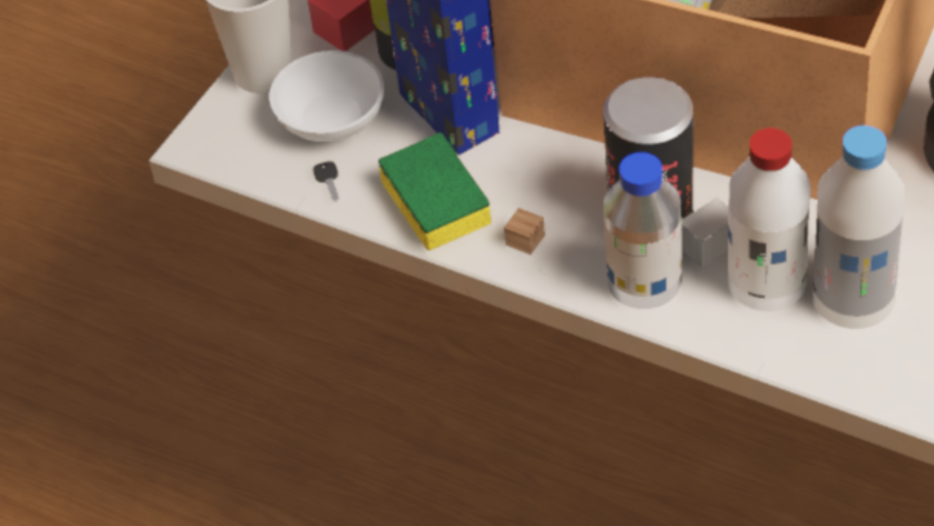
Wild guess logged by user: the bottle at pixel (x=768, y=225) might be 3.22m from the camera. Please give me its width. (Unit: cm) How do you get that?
Distance ~ 159.0 cm
Edge pixels: (728, 219), (808, 219)
Size in pixels = 808 - 728 = 80 px
Focal length ~ 2220 px
Physical size = distance * size in pixels / focal length = 159.0 * 80 / 2220 = 5.7 cm
